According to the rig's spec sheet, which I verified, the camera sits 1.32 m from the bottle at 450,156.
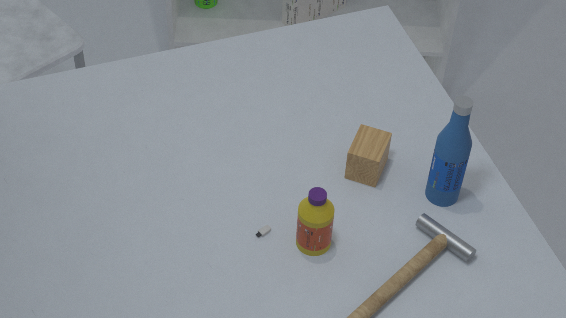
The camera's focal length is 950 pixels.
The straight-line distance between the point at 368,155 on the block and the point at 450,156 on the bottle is 0.13 m.
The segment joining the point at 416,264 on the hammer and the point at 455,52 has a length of 1.58 m.
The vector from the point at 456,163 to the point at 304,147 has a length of 0.25 m.
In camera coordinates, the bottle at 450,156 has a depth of 1.32 m.
